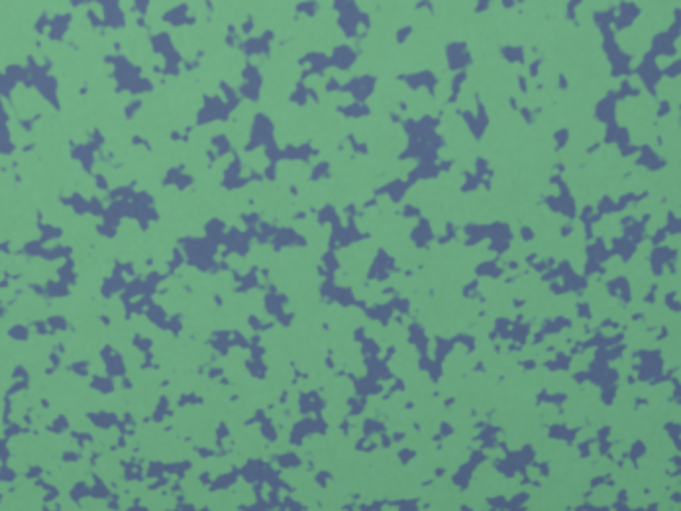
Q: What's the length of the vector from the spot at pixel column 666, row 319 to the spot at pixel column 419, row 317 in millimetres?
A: Roughly 66mm.
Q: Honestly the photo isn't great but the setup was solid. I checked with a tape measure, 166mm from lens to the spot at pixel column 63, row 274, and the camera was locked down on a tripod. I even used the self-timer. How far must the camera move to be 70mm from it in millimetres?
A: 96mm.
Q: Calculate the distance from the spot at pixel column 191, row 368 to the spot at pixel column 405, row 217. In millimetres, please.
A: Roughly 70mm.
